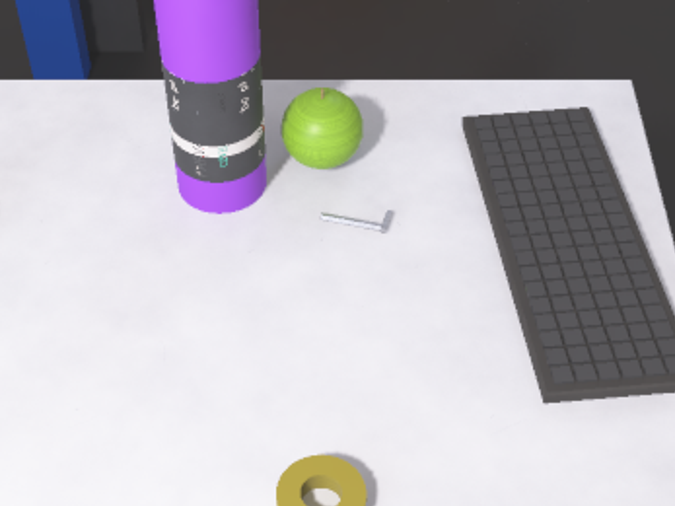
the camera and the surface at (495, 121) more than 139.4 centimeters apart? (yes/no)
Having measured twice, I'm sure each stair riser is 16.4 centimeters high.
No.

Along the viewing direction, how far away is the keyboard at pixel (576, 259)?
Approx. 103 centimeters.

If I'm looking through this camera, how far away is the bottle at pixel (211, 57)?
Approx. 96.3 centimeters.

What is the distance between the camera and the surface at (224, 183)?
Approx. 106.6 centimeters.

